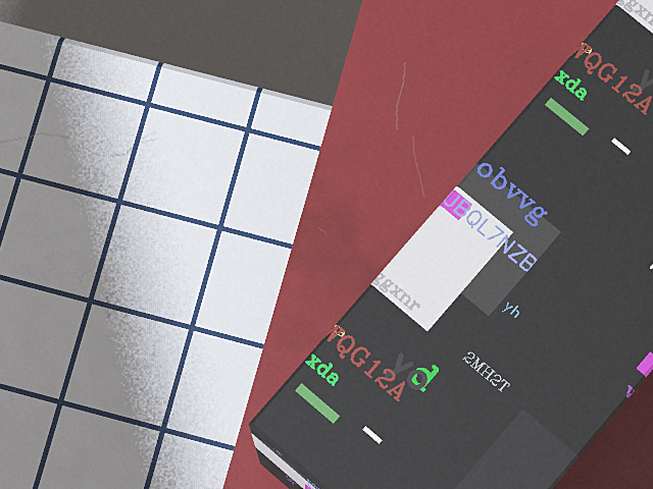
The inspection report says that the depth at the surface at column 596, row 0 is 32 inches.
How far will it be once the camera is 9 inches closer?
23 inches
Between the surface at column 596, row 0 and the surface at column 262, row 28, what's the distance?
49 inches
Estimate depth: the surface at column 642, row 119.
26 inches
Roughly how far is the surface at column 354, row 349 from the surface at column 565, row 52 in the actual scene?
8 inches
